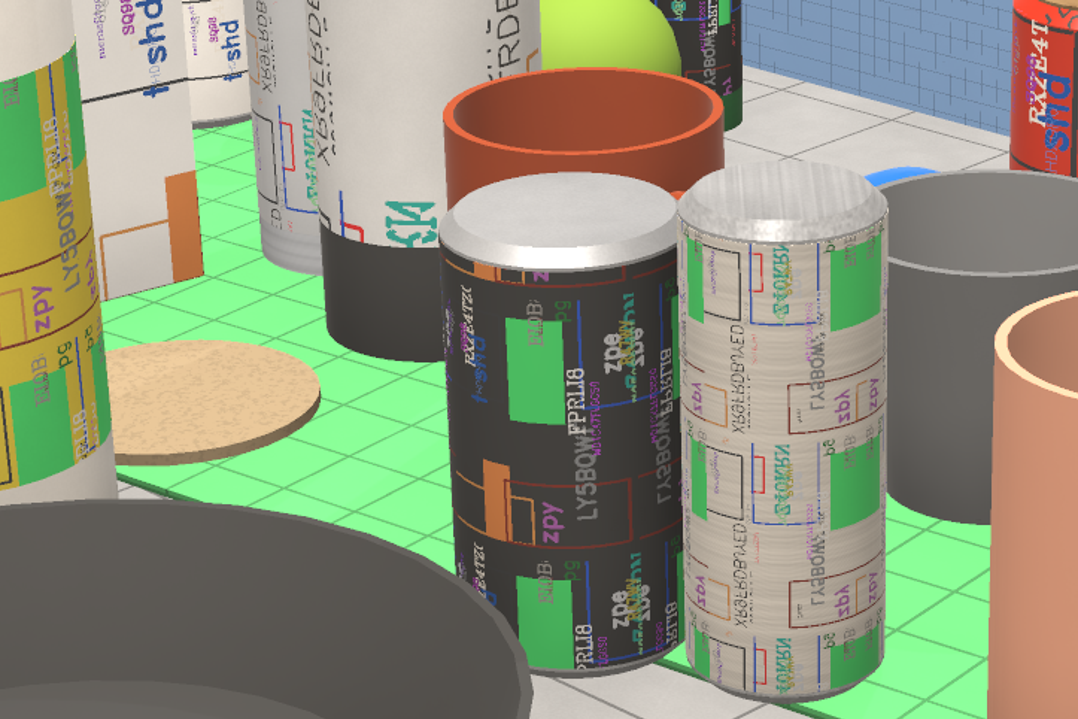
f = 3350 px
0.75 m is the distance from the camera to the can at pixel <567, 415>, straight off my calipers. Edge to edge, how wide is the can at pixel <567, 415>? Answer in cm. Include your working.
Depth = 75.0 cm (as stated)
Edges: (449, 427), (680, 423)
Apparent size = sqrt((680 - 449)**2 + (427 - 423)**2) = 231 px
Physical size = depth * apparent size / focal length = 75.0 * 231 / 3350 = 5.2 cm
